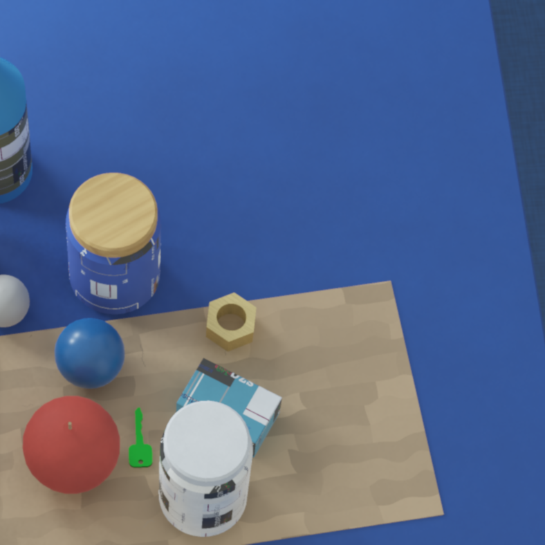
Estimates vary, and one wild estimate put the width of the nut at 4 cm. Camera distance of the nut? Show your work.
Actual size ≈ 3.8 cm
Opposite edges: (208, 319), (254, 324)
Size in the image = √((254 − 208)² + (324 − 319)²) = 46 px
Focal length ≈ 2200 px
Distance = focal length × actual size / size in the image = 2200 × 3.8 / 46 = 181.7 cm
